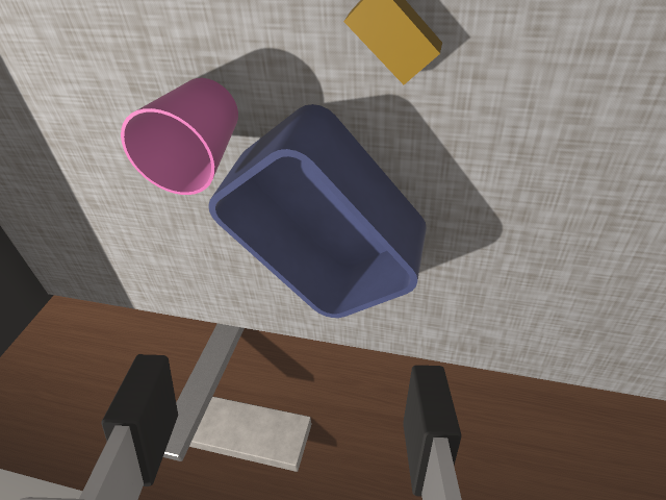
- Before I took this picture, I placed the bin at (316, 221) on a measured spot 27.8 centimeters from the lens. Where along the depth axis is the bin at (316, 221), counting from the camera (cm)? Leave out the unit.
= 27.8
